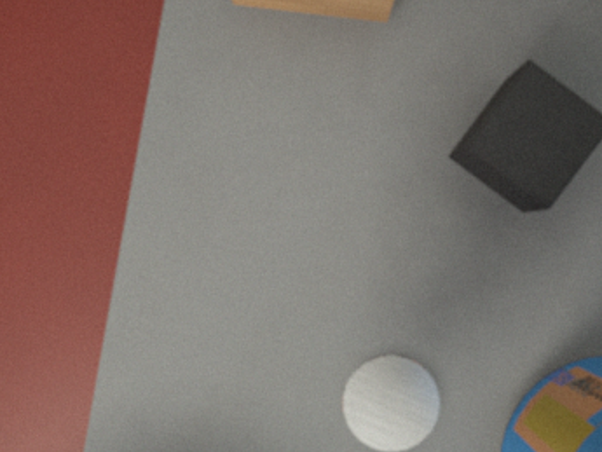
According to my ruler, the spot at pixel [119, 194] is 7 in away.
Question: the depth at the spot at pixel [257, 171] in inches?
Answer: Depth: 7 in.

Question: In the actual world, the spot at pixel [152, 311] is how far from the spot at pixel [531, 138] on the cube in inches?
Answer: I get 4 in.

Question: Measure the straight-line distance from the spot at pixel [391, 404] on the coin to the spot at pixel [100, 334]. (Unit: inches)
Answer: Straight line: 3 in.

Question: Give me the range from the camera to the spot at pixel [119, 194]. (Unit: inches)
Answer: You said it's 7 in.

